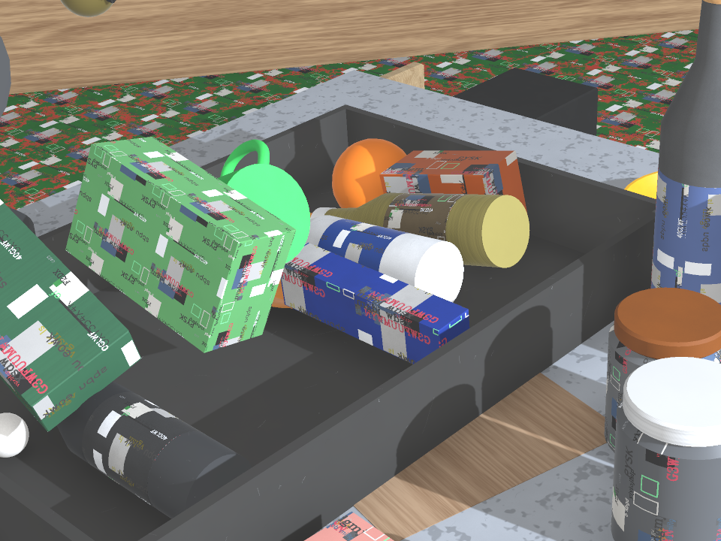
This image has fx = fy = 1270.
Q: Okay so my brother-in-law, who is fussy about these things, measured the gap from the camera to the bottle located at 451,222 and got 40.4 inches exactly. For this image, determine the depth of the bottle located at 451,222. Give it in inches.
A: 40.4 inches
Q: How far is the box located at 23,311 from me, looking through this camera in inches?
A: roughly 35.1 inches
